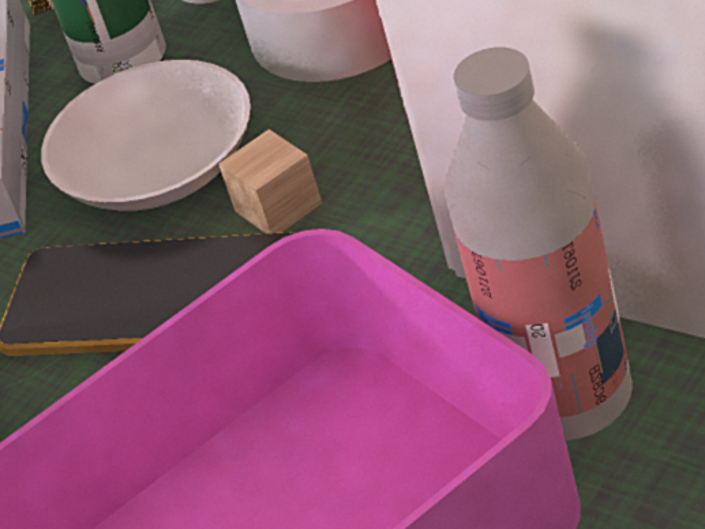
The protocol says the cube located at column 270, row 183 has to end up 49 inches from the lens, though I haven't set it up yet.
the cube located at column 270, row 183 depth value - 41 inches
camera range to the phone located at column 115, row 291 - 41 inches
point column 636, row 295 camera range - 37 inches
